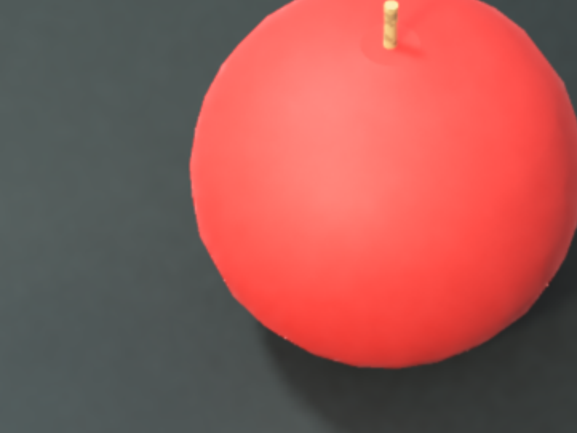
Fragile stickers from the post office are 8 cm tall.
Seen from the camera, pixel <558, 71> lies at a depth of 48 cm.
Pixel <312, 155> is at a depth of 38 cm.
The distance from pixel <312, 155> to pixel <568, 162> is 5 cm.
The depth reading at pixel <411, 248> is 38 cm.
